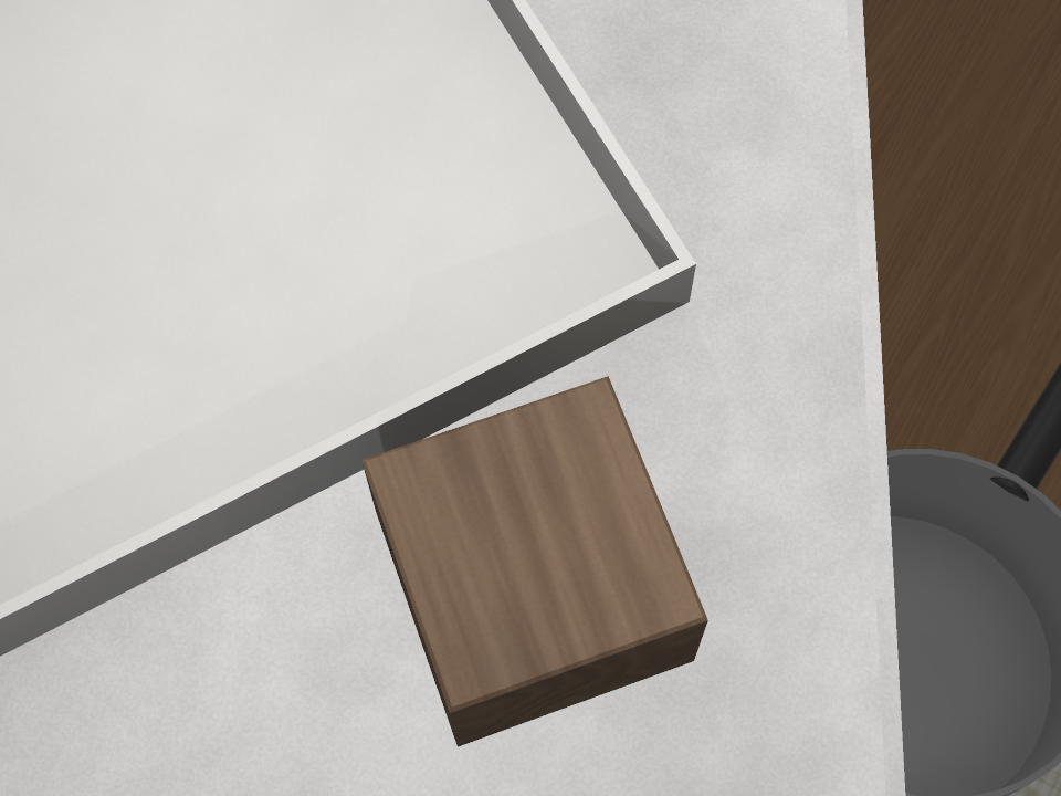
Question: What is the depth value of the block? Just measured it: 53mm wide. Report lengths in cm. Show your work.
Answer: Real size = 5.3 cm, as given
Edge pixels: (407, 604), (664, 514)
Apparent size = sqrt((664 - 407)**2 + (604 - 514)**2) = 272 px
Focal length ~ 1810 px
Distance from the camera = focal length * real size / apparent size = 1810 * 5.3 / 272 = 35.3 cm
